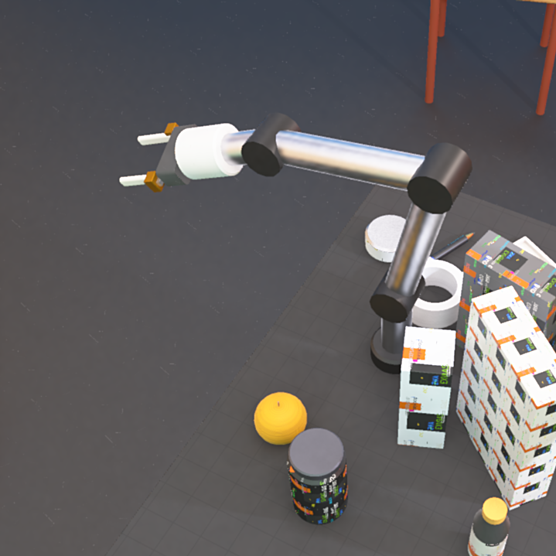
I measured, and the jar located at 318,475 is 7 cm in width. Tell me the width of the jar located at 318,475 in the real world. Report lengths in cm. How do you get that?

True span = 7.0 cm, as given
No estimate is needed, so the answer is 7.0 cm.
